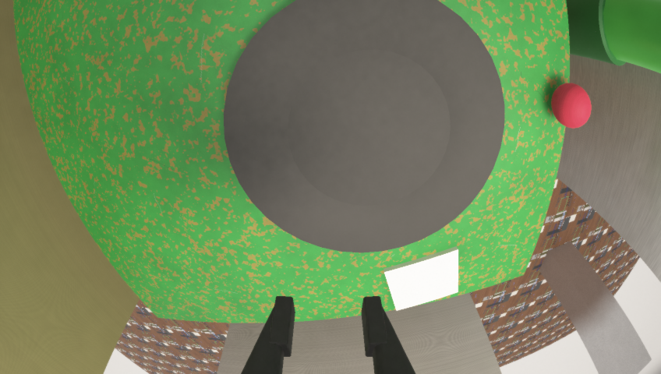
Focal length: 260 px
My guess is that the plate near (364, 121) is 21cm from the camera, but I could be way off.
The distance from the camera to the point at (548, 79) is 17.3cm.
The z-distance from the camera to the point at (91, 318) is 28.7cm.
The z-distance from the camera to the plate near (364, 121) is 19.7cm.
